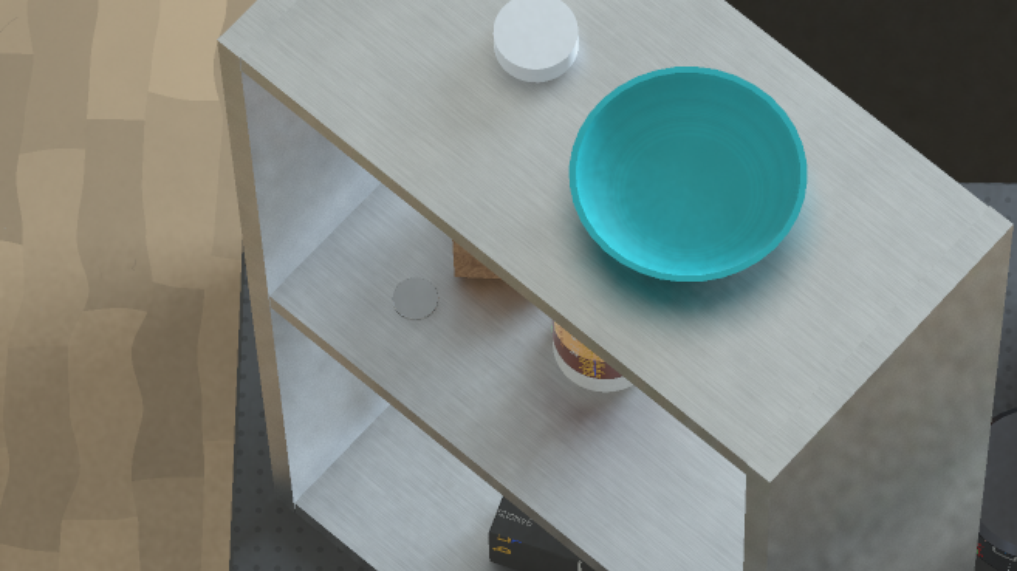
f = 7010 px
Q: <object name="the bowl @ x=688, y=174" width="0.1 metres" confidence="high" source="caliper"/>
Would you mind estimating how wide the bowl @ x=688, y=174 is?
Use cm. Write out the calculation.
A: Actual size = 10.0 cm (from the question)
There's nothing to calculate: the width is 10.0 cm.
